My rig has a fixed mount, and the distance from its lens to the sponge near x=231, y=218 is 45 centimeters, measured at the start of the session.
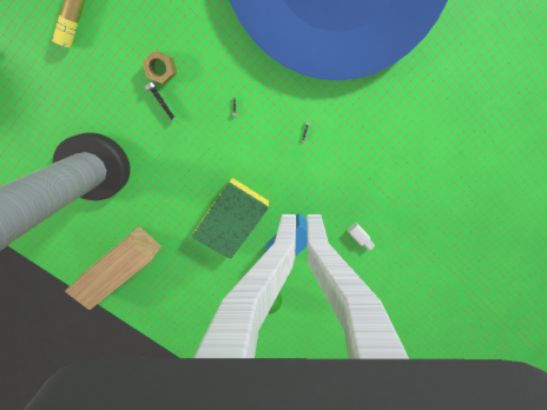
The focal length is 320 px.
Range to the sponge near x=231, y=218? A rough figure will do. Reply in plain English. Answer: That's given as 45 centimeters.
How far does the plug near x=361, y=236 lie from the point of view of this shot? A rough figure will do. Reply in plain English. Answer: Depth: 47 centimeters.
